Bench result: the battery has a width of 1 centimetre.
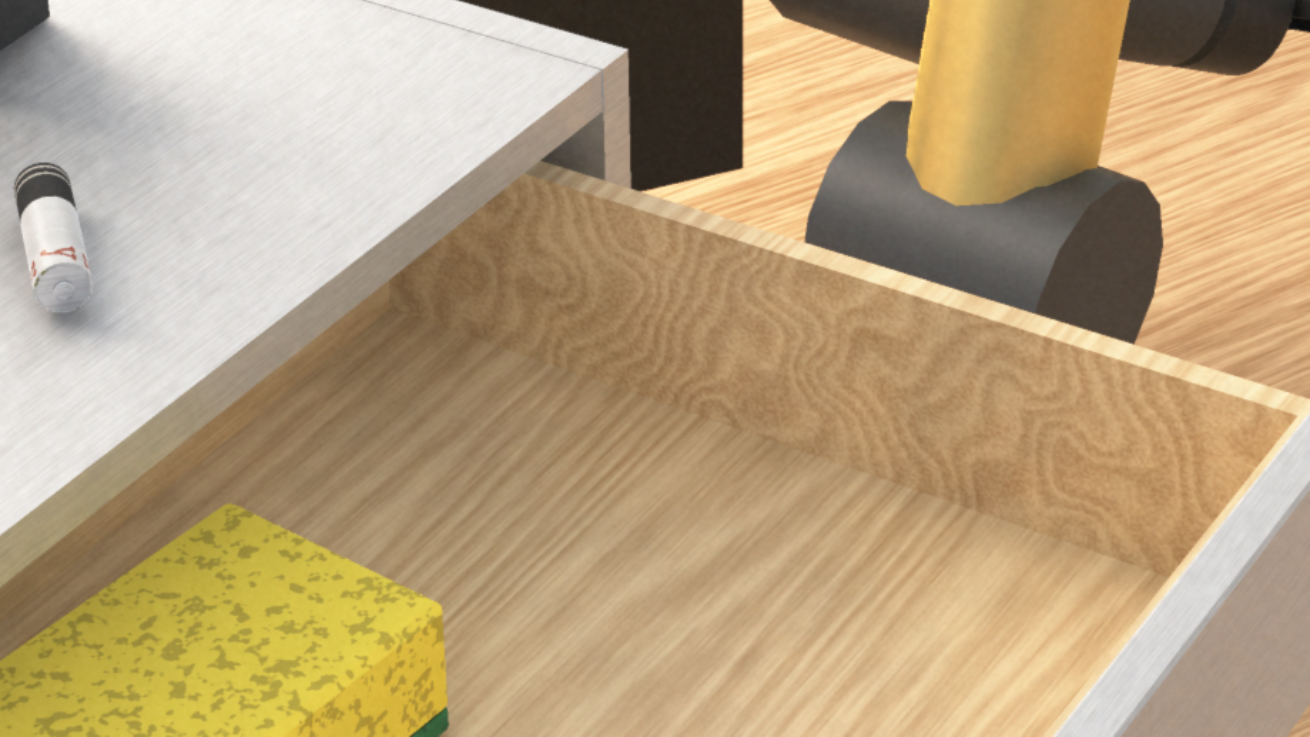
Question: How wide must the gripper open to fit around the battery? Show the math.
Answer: True size ≈ 1.0 cm (as stated)
Answer: 1.0 cm
